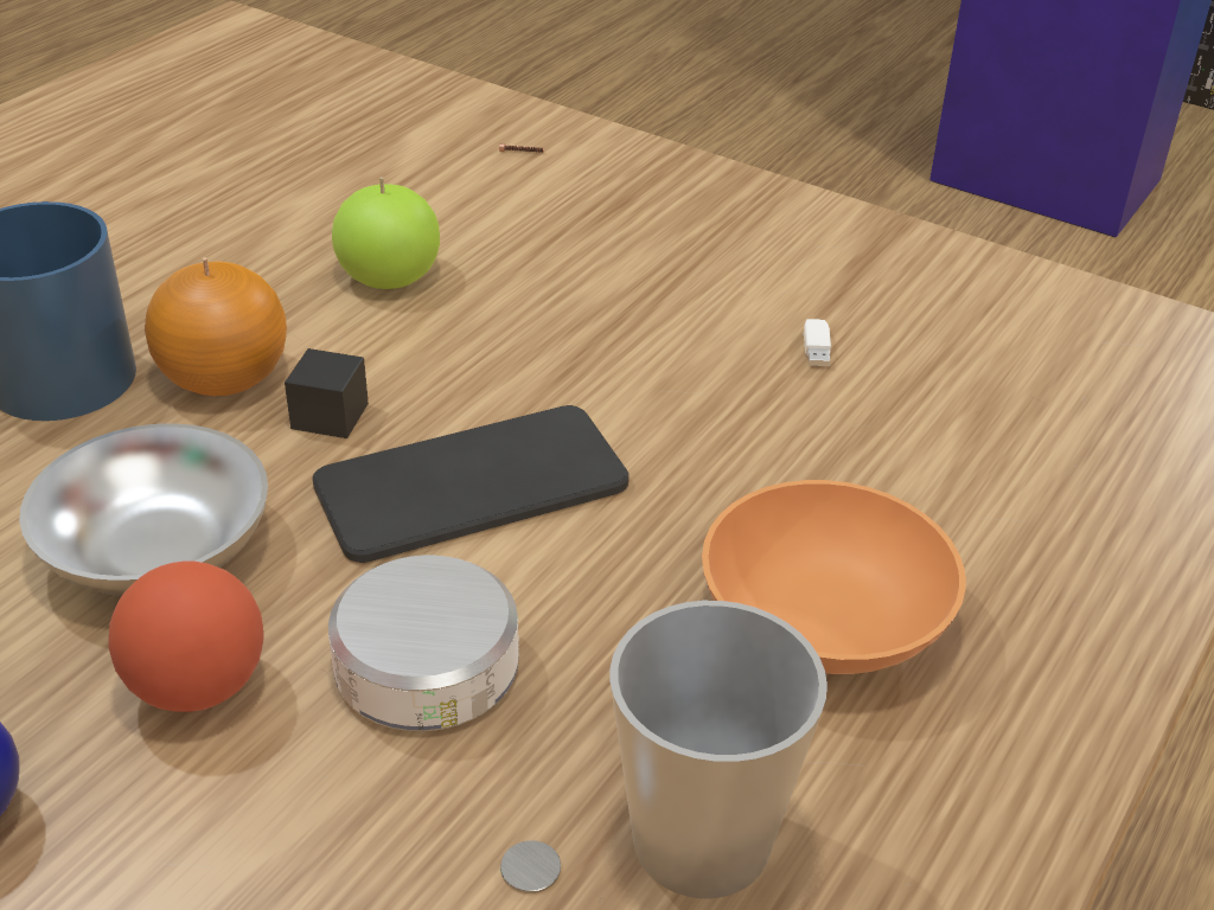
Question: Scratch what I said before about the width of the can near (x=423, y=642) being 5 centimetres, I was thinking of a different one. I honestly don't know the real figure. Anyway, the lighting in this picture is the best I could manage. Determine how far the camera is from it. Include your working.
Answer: Real size ≈ 8.2 cm
Opposite edges: (330, 646), (517, 639)
Apparent size = √((517 − 330)² + (646 − 639)²) = 187 px
Focal length ≈ 1510 px
Distance = focal length × real size ÷ apparent size = 1510 × 8.2 ÷ 187 = 66.2 cm
